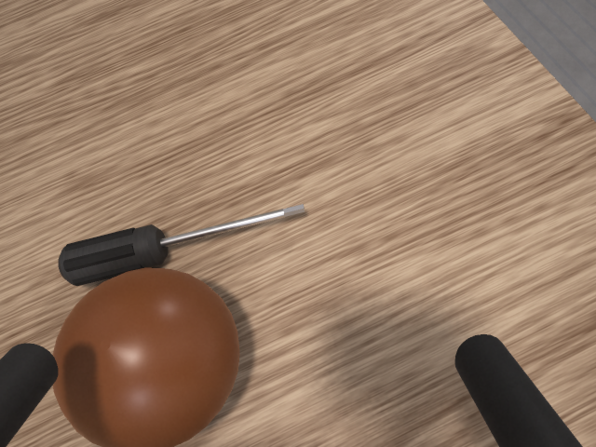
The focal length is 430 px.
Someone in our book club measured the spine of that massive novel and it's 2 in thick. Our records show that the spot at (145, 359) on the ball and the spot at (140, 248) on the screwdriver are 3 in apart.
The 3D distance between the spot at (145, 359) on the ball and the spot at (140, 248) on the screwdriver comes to 3 in.
